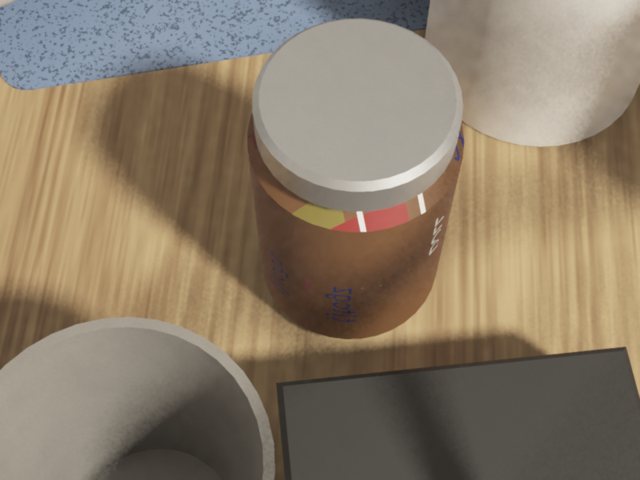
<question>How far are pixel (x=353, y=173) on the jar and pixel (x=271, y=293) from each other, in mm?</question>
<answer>approximately 101 millimeters</answer>
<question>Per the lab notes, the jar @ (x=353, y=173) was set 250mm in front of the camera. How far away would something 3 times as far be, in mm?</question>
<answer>750 millimeters</answer>
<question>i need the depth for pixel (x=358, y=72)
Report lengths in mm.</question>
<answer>approximately 264 millimeters</answer>
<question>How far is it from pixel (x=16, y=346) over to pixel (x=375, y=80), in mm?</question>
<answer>approximately 155 millimeters</answer>
